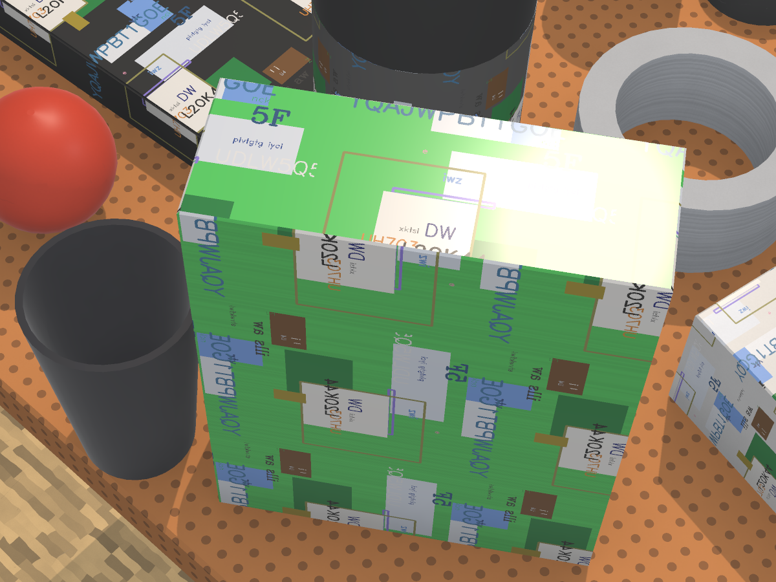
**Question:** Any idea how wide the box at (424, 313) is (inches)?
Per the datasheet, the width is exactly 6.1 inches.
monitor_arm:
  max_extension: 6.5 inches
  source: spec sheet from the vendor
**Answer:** According to the information above, 6.1 inches.

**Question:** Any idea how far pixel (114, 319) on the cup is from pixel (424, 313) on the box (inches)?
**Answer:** Straight line: 7.3 inches.

